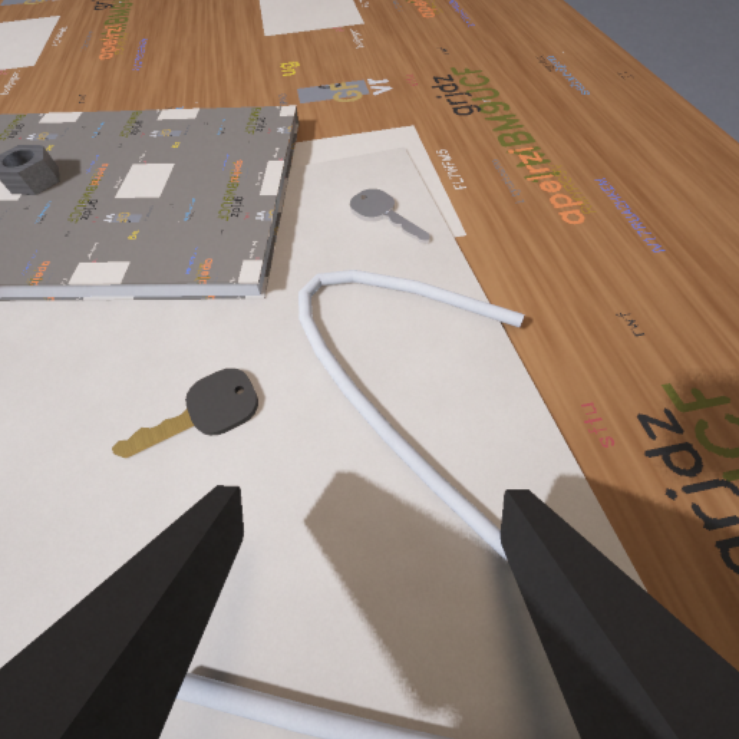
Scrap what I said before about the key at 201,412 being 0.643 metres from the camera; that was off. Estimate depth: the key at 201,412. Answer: 0.16 metres
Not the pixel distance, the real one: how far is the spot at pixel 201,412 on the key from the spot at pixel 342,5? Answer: 0.434 metres
